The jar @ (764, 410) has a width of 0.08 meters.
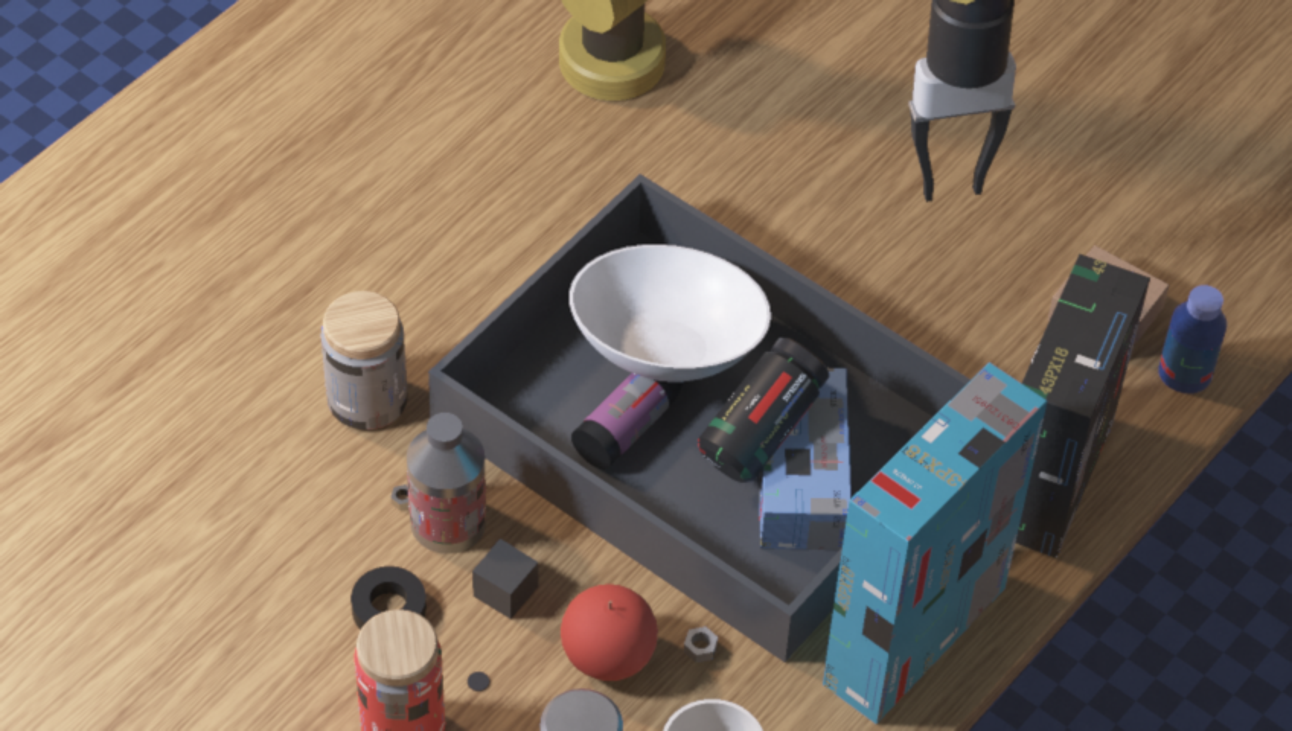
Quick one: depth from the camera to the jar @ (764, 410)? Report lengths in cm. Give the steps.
Physical span = 8.0 cm (your figure)
Edges: (736, 388), (790, 430)
Span in the image = sqrt((790 - 736)**2 + (430 - 388)**2) = 68 px
Focal length ~ 3030 px
Distance from the camera = focal length * physical span / span in the image = 3030 * 8.0 / 68 = 356.5 cm
